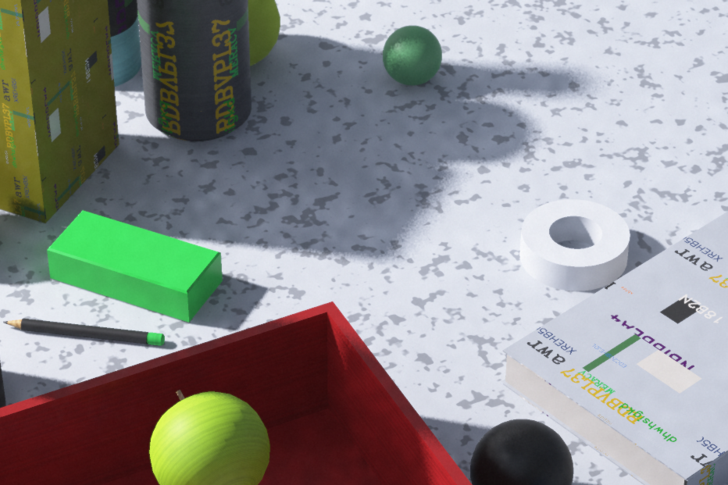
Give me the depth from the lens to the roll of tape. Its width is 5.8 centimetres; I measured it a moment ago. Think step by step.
Actual span ≈ 5.8 cm (given)
Opposite edges: (521, 239), (627, 250)
Span in pixels = √((627 - 521)² + (250 - 239)²) = 107 px
Focal length ≈ 2290 px
Depth = focal length × actual span / span in pixels = 2290 × 5.8 / 107 = 124.1 cm
